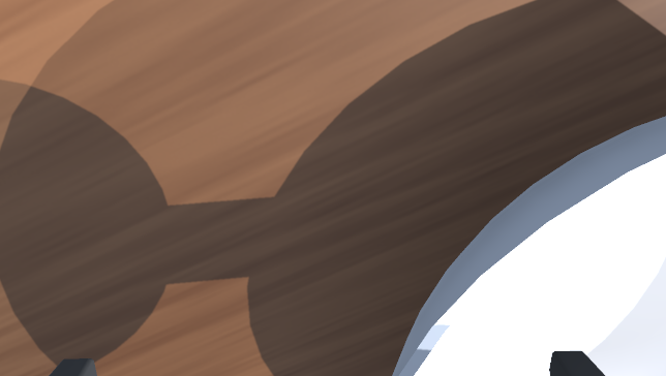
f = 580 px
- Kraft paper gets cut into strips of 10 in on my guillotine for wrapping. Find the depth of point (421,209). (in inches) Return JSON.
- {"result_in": 5.7}
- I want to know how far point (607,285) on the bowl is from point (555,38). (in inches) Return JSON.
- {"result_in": 3.1}
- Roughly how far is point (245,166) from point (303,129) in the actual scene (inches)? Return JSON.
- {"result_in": 0.6}
